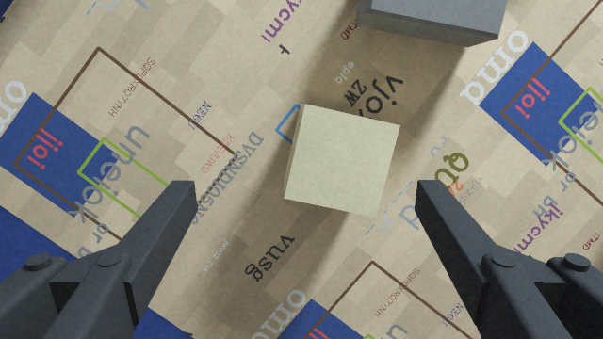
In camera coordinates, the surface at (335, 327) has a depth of 0.22 metres.
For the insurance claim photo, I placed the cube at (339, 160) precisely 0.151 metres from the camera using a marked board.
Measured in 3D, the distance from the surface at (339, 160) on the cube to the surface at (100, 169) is 0.113 metres.
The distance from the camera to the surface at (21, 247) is 0.189 metres.
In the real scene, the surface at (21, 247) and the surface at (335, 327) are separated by 0.158 metres, point to point.
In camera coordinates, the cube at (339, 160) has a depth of 0.151 metres.
